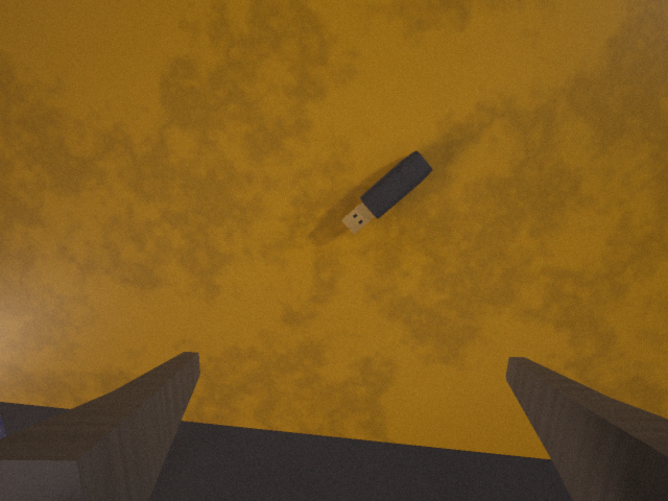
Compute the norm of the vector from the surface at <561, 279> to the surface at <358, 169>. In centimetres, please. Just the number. 10.6
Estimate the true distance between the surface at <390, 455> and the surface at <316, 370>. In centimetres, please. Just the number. 6.5
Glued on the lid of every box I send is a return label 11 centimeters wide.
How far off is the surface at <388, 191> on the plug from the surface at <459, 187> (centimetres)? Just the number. 3.5
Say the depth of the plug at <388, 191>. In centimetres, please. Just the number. 15.2
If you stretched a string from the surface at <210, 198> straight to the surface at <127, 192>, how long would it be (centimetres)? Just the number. 3.8
